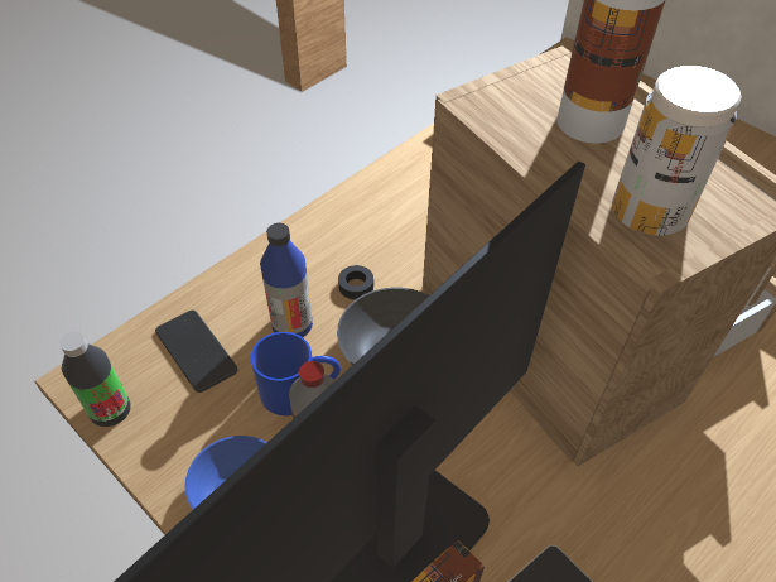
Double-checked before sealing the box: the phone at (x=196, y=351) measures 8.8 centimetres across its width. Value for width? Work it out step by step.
Real span = 8.8 cm, as given
No estimate is needed, so the answer is 8.8 cm.
